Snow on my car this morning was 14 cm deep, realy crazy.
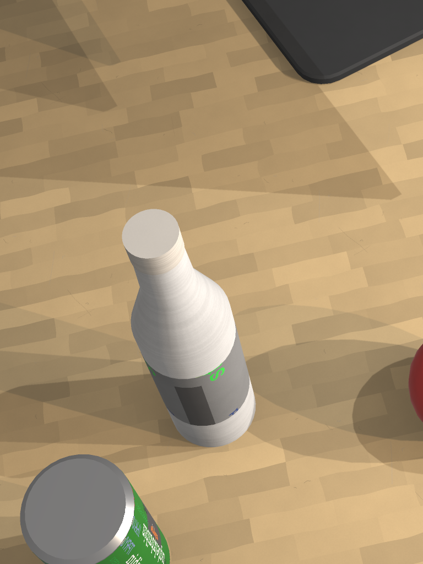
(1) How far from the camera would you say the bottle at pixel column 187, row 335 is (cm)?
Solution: 60 cm.
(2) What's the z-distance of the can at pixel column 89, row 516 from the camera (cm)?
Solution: 59 cm.
